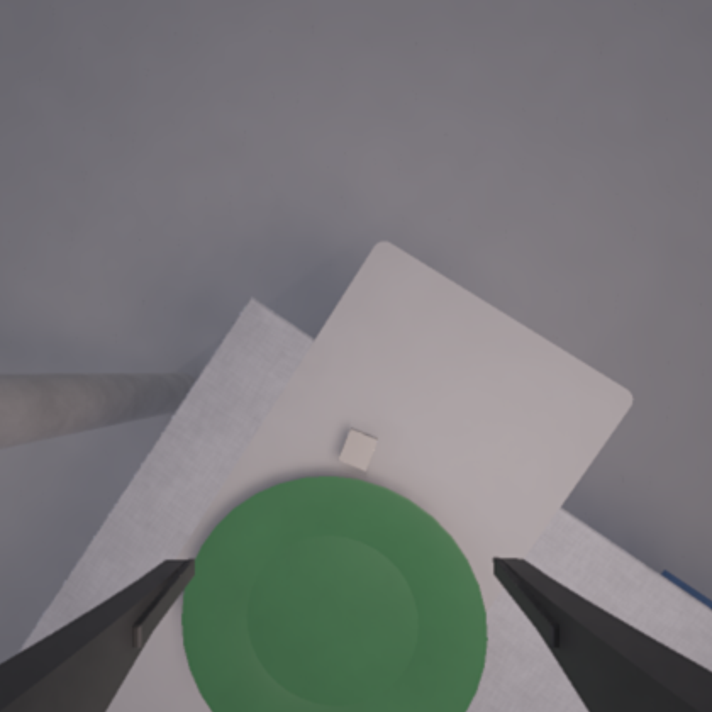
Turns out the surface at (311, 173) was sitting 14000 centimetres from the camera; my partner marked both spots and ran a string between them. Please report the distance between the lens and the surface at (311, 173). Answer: That 14000 centimetres doesn't fit this picture. I'd estimate 102.8 centimetres.
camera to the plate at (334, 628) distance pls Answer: 38.8 centimetres
